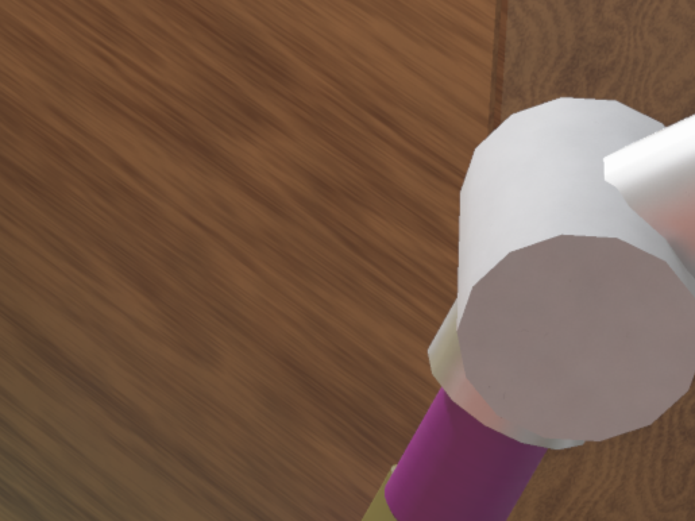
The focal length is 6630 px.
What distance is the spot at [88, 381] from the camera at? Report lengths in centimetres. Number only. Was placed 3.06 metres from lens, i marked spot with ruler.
306
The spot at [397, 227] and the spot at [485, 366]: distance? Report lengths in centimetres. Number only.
36
